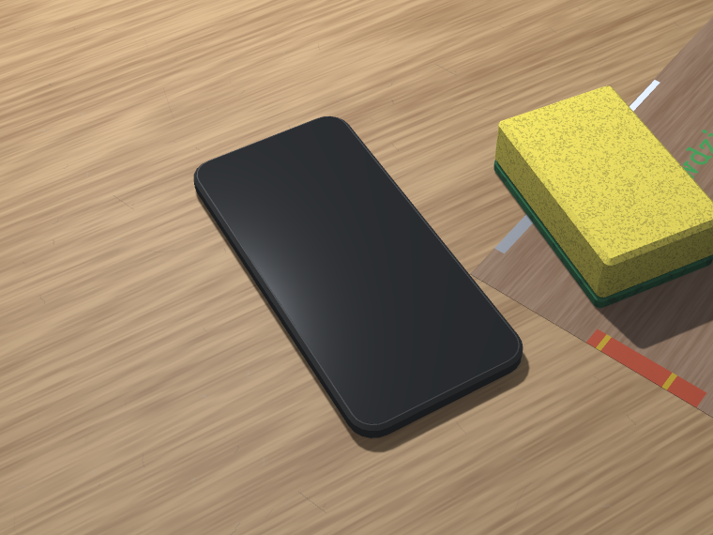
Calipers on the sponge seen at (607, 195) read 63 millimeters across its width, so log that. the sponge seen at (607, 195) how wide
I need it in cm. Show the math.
Actual size ≈ 6.3 cm (your figure)
No estimate is needed, so the answer is 6.3 cm.
